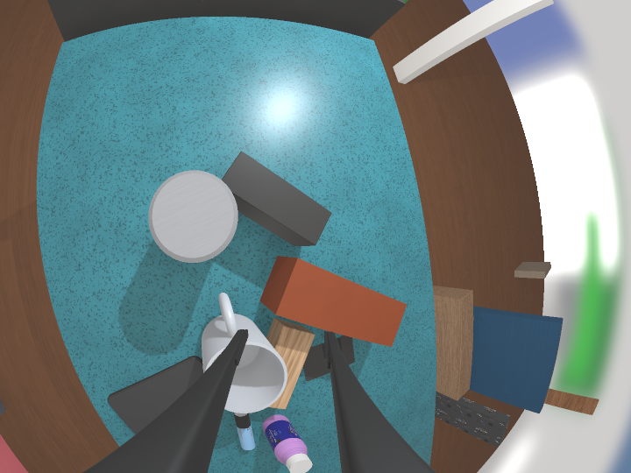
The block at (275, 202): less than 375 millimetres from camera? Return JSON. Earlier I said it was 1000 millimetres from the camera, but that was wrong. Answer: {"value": true}
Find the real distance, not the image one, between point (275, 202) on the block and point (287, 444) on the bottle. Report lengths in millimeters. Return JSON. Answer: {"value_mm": 296}
